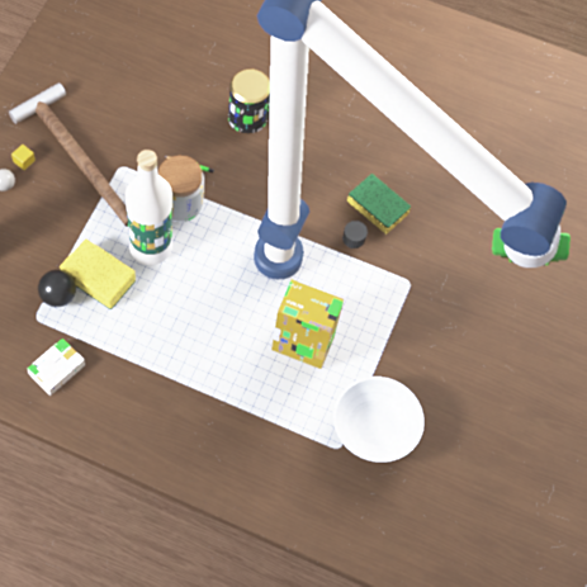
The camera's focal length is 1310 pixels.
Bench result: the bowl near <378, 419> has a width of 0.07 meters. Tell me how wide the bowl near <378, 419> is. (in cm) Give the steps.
Physical span = 7.0 cm, as given
So the width is 7.0 cm.
